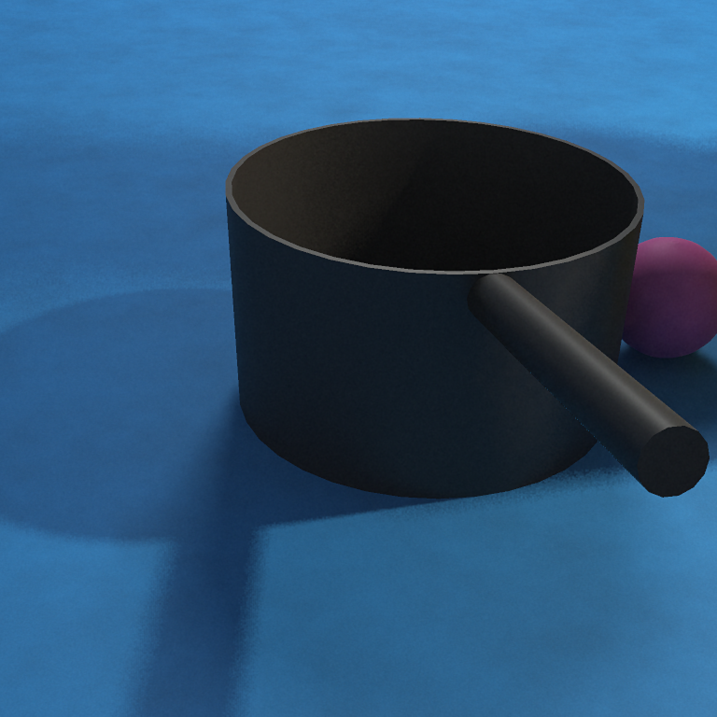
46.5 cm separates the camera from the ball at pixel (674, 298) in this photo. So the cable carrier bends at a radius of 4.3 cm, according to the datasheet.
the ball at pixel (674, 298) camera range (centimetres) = 46.5
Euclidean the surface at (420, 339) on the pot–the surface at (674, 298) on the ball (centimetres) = 14
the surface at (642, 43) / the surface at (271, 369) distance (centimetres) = 65.3
